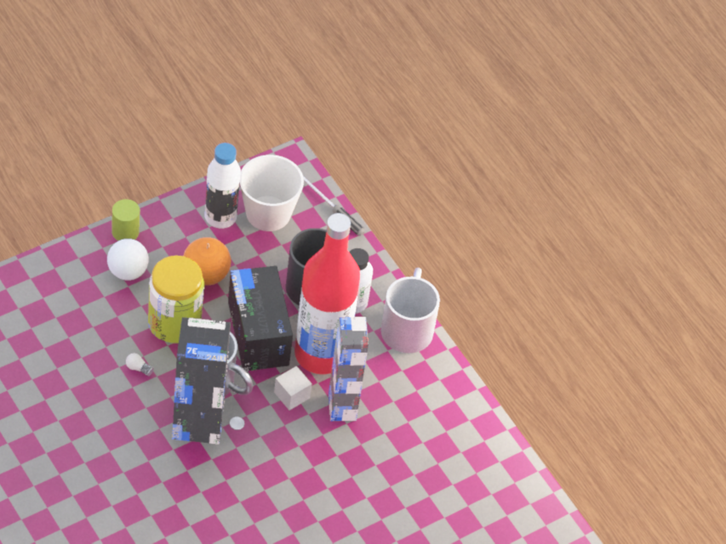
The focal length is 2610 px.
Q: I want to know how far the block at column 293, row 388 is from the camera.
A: About 3.57 m
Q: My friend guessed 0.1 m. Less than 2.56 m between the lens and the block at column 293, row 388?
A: No
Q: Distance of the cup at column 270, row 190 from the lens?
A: About 3.8 m
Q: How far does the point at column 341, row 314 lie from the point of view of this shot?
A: About 3.52 m
